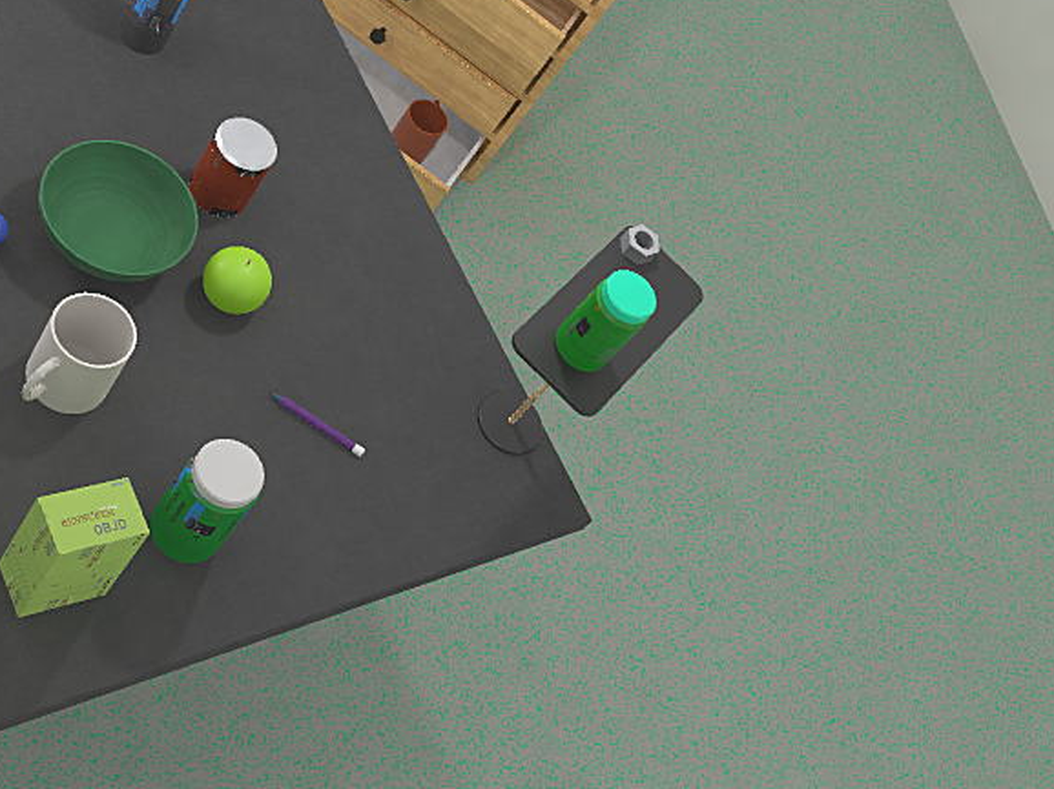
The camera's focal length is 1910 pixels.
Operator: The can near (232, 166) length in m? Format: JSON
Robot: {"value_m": 0.13}
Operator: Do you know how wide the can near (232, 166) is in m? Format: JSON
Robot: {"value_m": 0.07}
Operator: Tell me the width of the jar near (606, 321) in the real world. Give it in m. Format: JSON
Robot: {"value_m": 0.06}
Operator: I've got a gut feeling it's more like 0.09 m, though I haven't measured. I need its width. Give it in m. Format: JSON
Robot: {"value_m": 0.06}
